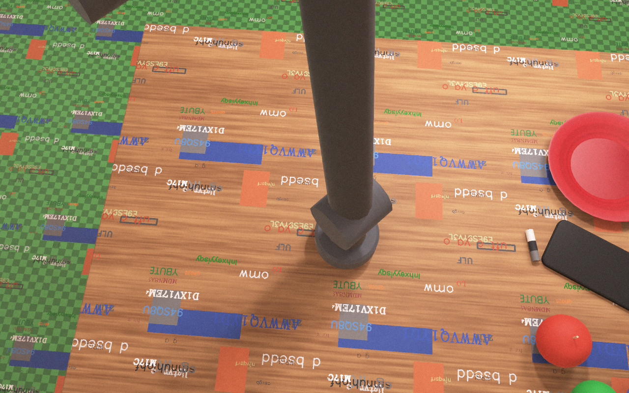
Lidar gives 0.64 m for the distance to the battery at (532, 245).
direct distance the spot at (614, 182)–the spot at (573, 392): 0.262 m
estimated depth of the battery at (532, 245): 0.64 m
